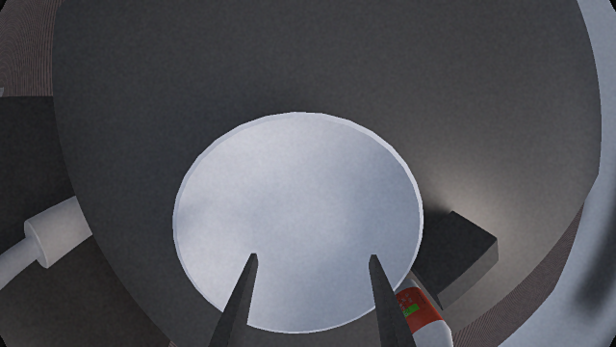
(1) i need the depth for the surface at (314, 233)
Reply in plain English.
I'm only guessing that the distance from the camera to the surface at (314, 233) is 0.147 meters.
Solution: Estimated at 0.17 meters.
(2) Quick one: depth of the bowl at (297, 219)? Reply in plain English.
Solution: That's 0.165 meters.
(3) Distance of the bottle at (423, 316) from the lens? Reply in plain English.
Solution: Roughly 0.143 meters from the viewpoint.
